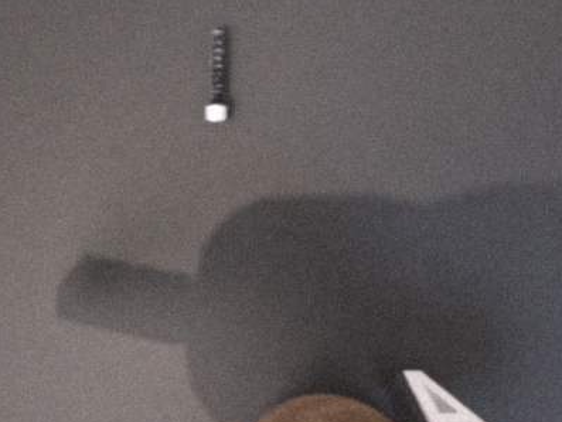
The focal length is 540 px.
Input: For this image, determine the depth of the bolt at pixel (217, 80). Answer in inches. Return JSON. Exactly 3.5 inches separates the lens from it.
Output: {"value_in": 3.5}
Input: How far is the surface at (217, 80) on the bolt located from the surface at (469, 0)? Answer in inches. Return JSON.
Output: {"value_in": 1.5}
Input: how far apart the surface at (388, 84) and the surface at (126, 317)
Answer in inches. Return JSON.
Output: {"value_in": 2.5}
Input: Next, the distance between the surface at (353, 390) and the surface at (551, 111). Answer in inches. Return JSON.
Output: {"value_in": 2.2}
